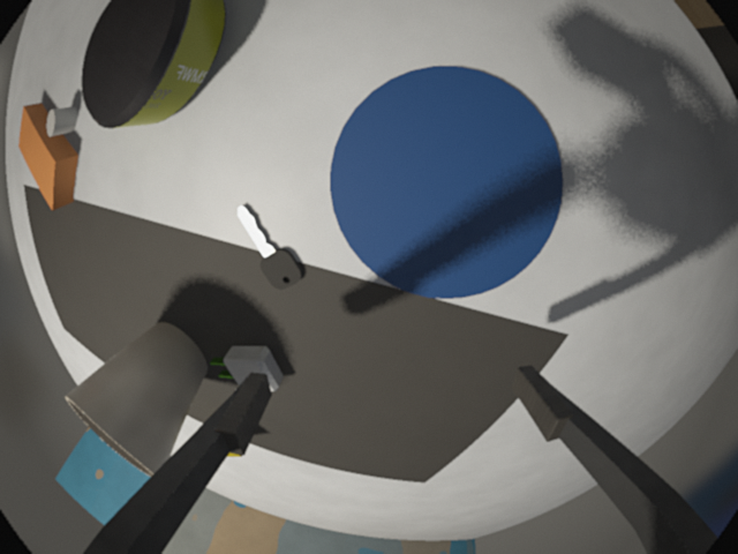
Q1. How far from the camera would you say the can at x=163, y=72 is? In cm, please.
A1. The camera is 6.1 centimetres from the can at x=163, y=72.

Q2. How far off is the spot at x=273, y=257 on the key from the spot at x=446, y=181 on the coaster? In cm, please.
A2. roughly 8.6 centimetres

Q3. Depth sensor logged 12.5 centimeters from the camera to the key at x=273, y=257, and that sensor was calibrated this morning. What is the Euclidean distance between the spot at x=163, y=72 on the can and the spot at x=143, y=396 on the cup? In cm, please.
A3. Straight line: 16.6 centimetres.

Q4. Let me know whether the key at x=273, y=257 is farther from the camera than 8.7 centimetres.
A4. yes

